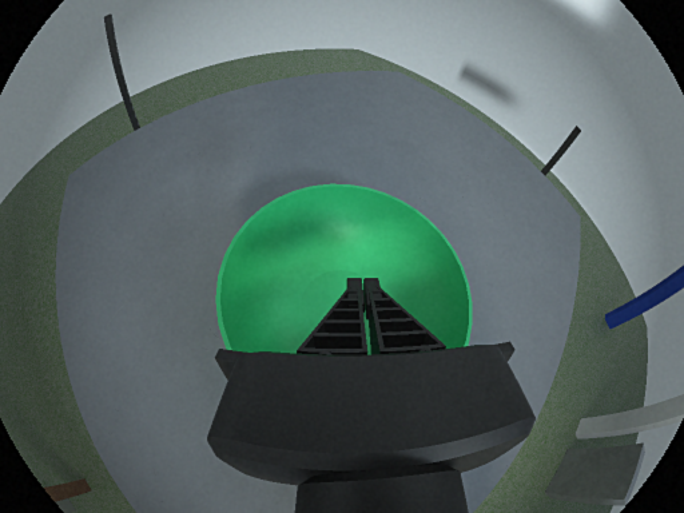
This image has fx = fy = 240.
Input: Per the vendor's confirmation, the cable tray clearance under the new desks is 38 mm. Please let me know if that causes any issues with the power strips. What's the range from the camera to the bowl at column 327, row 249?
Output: 213 mm
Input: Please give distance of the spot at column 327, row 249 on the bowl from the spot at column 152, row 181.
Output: 261 mm
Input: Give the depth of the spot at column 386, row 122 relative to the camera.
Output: 382 mm
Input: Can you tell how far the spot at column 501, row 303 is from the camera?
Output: 227 mm
